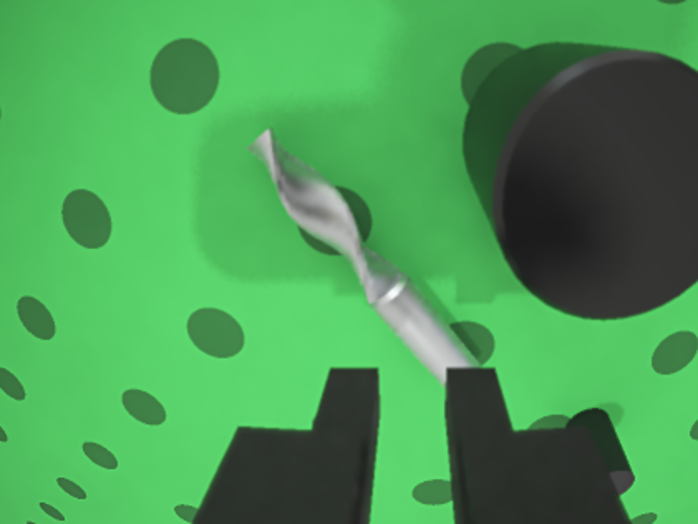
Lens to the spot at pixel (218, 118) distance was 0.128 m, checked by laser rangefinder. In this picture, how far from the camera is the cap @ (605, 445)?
Approximately 0.147 m
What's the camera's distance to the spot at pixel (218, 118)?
0.128 m
